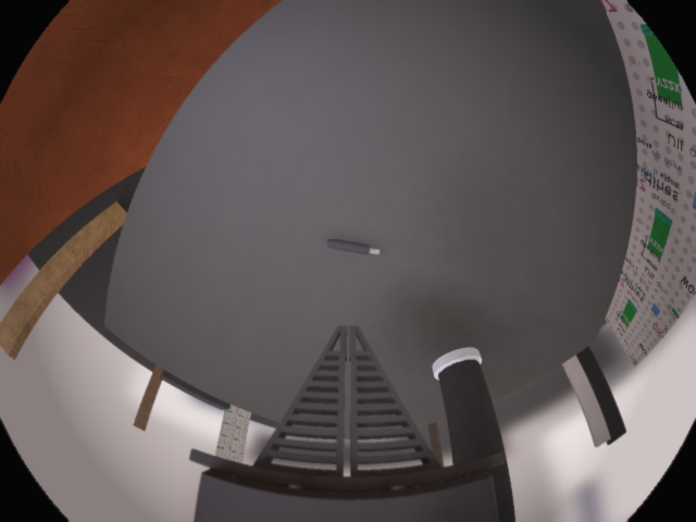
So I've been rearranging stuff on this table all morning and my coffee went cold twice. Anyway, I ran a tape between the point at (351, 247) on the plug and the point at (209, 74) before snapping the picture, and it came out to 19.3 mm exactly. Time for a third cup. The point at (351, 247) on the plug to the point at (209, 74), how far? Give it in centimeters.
Roughly 19.3 centimetres. The 19.3 mm figure must have the wrong number or unit.
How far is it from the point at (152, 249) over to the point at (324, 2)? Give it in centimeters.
29.8 centimetres.
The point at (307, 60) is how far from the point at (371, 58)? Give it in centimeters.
4.5 centimetres.
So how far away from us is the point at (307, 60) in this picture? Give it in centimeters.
12.2 centimetres.
